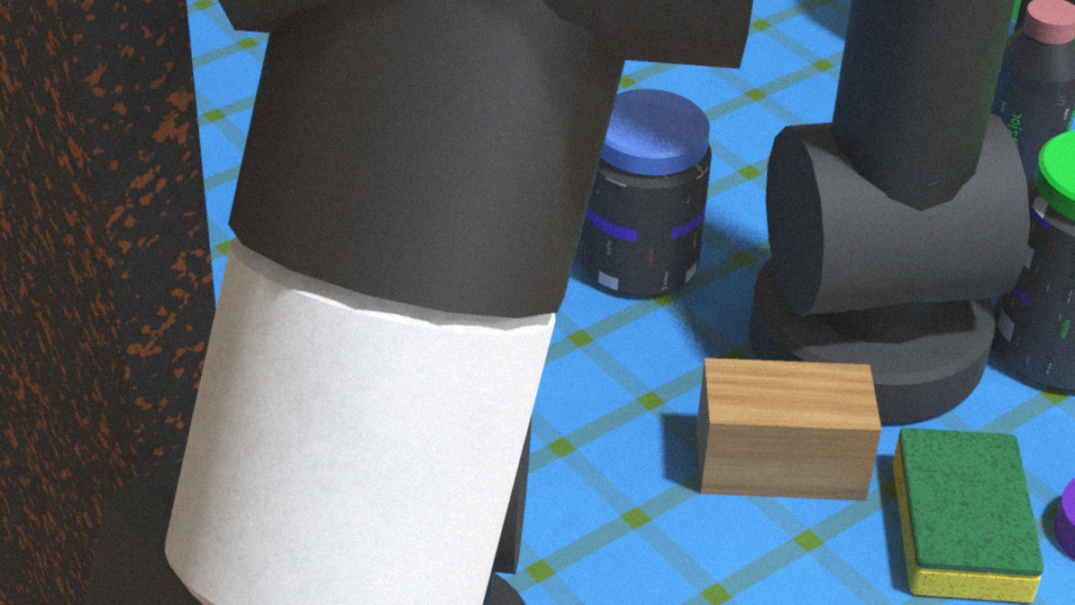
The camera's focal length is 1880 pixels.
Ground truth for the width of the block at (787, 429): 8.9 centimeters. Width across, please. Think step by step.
Physical size = 8.9 cm (given)
No estimate is needed, so the answer is 8.9 cm.
